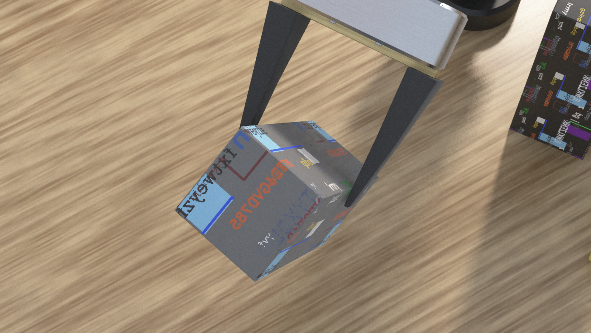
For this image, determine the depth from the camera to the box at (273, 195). I'd say 29.9 inches.
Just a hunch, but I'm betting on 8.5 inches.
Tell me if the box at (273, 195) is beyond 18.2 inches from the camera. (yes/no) yes
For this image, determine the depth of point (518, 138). Its depth is about 44.3 inches.
